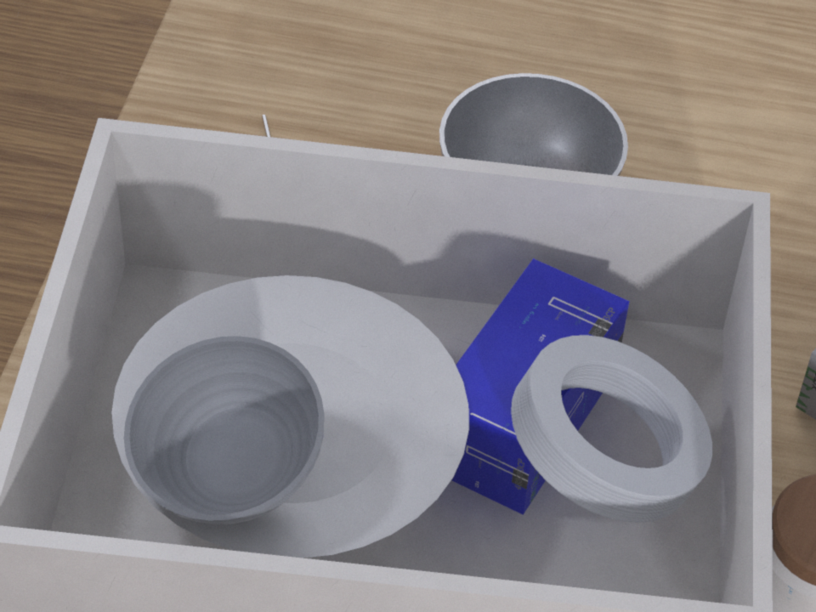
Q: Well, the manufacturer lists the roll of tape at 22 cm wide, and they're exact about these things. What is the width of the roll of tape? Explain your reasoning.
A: True size ≈ 22.0 cm, as given
Answer: 22.0 cm
